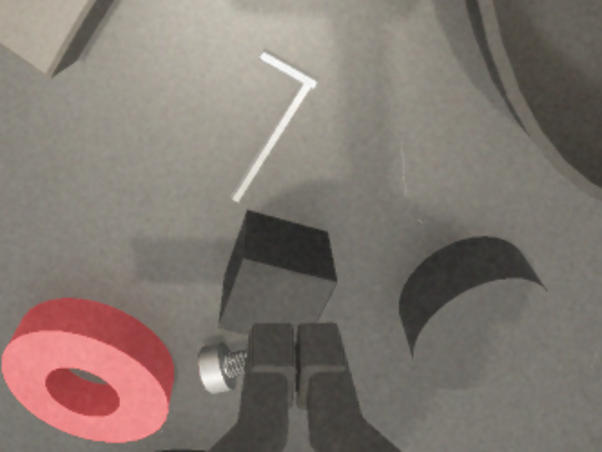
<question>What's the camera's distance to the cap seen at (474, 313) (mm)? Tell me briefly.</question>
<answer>The depth of the cap seen at (474, 313) is 155 mm.</answer>
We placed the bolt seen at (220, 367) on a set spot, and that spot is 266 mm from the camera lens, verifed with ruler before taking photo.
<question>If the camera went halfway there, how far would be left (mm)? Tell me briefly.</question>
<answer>Going by the figure you gave, it's 133 mm.</answer>
